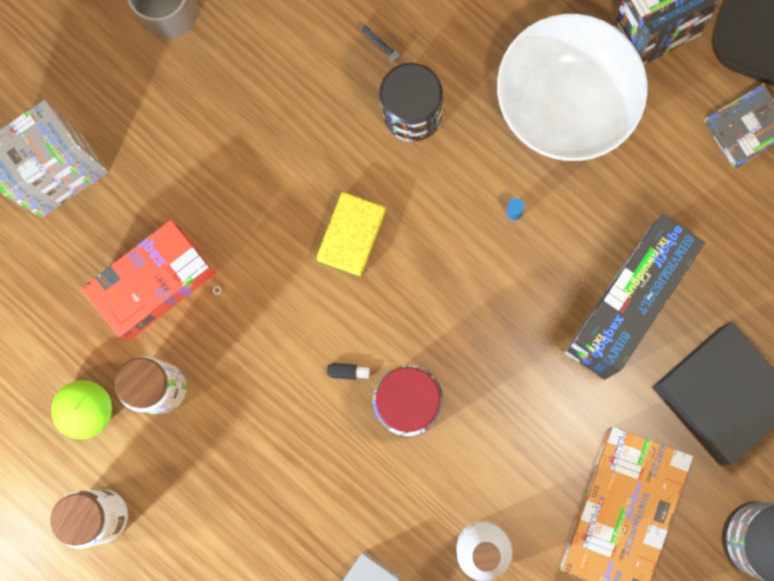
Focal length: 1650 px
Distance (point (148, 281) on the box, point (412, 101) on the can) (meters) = 0.37
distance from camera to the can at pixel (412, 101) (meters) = 1.91
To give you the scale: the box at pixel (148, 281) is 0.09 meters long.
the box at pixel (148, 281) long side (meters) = 0.09
